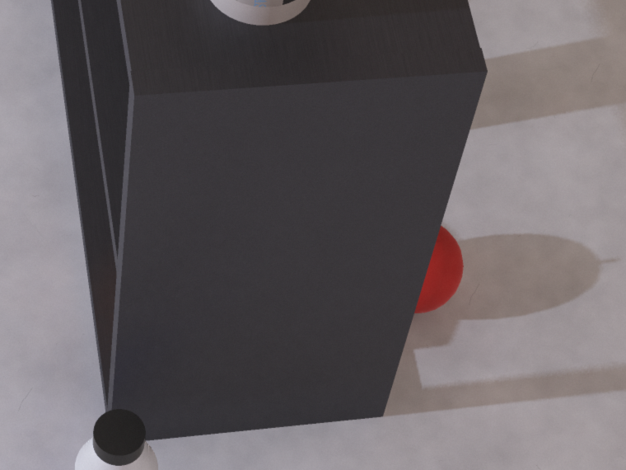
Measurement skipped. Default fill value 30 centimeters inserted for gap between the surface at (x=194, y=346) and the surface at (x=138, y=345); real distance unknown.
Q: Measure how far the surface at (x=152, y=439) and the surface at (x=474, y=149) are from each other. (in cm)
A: 33
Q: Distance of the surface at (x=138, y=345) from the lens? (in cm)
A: 127
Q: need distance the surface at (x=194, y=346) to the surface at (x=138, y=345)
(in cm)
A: 4
